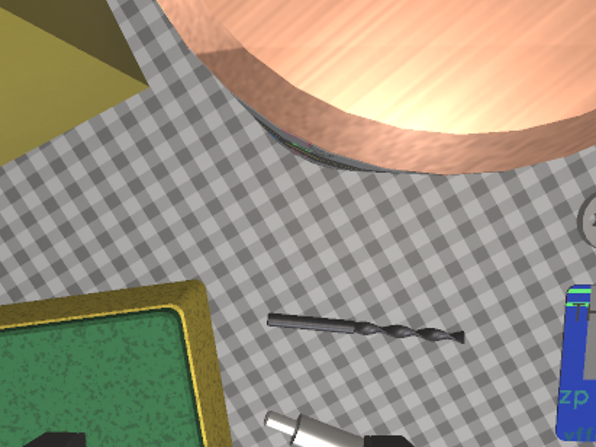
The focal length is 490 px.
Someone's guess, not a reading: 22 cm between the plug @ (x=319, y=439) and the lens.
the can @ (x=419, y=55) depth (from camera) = 4.9 cm.
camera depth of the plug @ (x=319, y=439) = 15.9 cm.
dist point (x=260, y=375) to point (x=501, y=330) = 8.2 cm.
